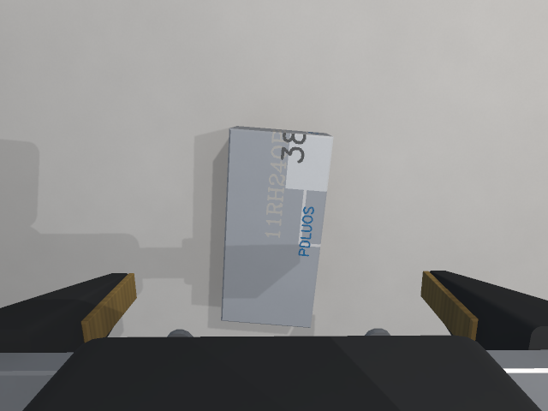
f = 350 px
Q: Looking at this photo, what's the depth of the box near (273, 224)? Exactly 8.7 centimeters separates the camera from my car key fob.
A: I'd estimate 16.3 centimeters.
